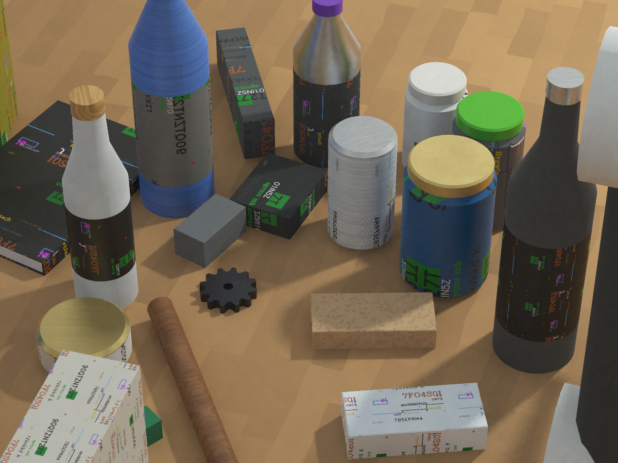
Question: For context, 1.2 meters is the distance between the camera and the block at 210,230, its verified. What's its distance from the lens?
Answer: 1.2 meters

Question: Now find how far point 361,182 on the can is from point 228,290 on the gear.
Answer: 0.12 meters

